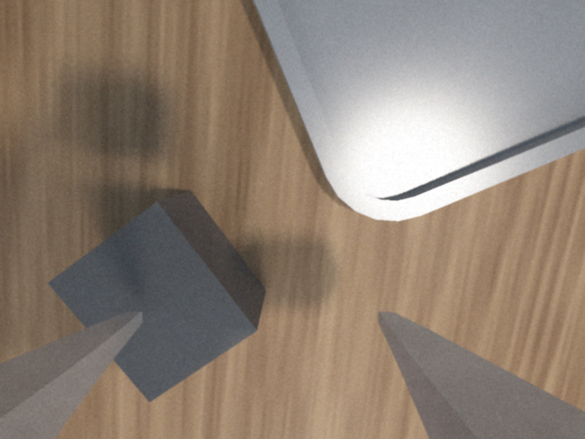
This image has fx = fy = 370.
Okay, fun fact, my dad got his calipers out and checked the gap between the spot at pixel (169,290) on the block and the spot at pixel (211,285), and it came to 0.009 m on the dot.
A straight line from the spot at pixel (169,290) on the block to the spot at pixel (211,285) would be 0.009 m long.
